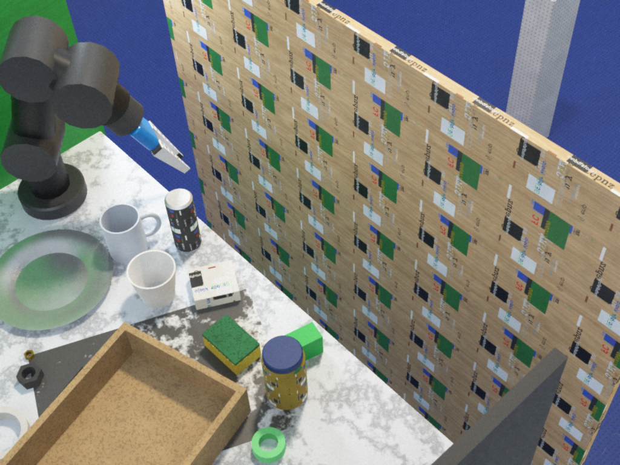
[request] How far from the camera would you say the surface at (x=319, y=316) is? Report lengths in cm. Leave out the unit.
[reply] 222
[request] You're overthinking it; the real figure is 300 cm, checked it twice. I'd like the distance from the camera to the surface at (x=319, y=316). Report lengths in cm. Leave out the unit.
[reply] 300
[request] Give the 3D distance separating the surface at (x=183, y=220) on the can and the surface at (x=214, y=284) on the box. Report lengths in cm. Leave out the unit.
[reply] 18
